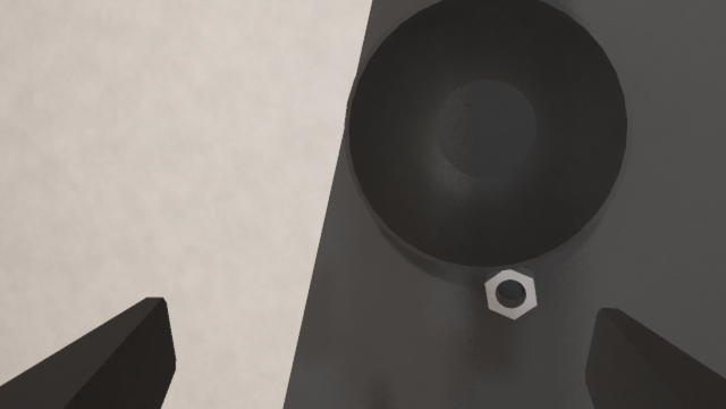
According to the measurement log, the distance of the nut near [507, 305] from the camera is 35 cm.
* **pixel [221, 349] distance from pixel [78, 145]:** 52.3 cm
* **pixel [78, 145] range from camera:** 120.1 cm
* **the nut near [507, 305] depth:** 35 cm
